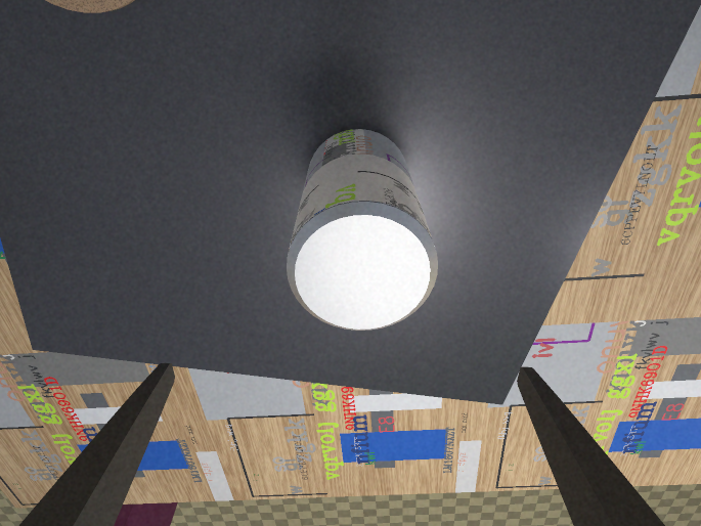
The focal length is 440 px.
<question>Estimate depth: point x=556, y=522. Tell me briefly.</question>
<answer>Roughly 67 inches.</answer>
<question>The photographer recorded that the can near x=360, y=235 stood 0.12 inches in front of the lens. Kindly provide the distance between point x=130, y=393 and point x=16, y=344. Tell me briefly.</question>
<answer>Roughly 4 inches.</answer>
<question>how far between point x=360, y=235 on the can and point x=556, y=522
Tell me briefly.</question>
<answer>Looks like 78.4 inches.</answer>
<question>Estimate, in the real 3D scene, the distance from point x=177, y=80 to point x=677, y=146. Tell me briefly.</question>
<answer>Straight line: 12.4 inches.</answer>
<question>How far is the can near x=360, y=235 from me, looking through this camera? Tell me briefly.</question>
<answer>About 7 inches, going by the photo. Is 0.12 inches a typo?</answer>
